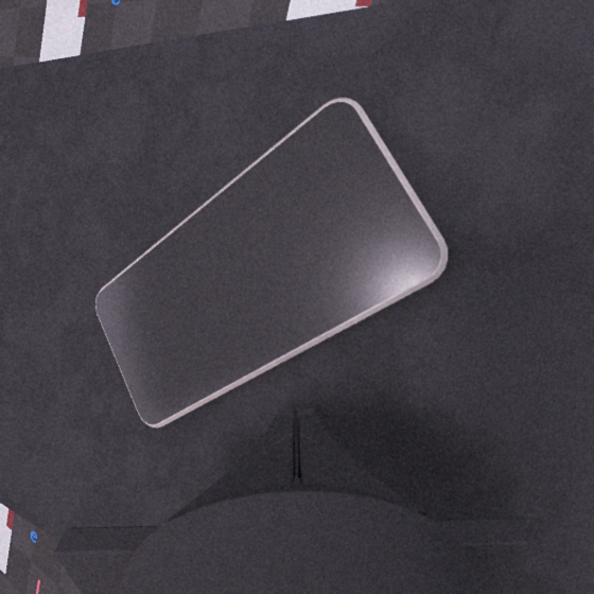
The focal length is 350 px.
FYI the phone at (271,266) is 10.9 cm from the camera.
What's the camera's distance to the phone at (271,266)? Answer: 10.9 cm.
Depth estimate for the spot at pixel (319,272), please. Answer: 10.3 cm.
